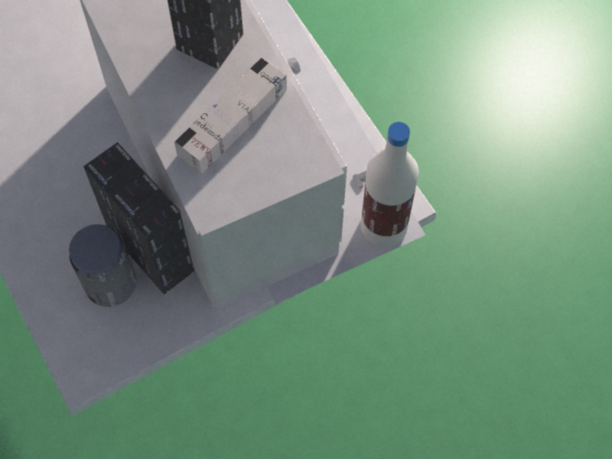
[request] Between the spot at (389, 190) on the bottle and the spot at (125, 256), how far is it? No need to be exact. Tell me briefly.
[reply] Somewhere around 40 cm.
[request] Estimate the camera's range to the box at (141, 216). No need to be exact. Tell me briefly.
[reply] Approximately 150 cm.
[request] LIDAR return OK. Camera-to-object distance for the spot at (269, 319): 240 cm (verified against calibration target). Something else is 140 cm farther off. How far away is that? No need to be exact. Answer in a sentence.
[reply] It works out to 380 cm.
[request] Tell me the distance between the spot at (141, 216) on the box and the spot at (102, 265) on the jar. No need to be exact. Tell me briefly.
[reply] 11 cm
